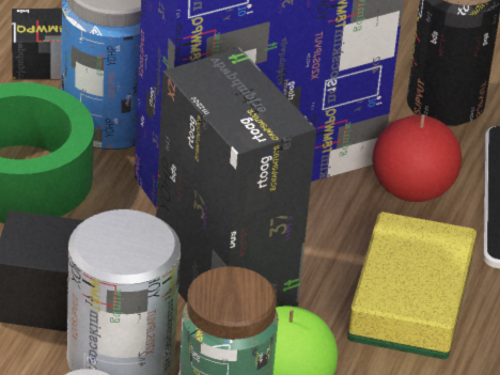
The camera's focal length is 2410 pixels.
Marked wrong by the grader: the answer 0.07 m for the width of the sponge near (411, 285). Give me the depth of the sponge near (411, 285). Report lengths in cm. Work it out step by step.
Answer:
Real size ≈ 7.2 cm
Edges: (360, 274), (462, 295)
Apparent size = √((462 − 360)² + (295 − 274)²) = 104 px
Distance = focal length × real size ÷ apparent size = 2410 × 7.2 ÷ 104 = 166.8 cm
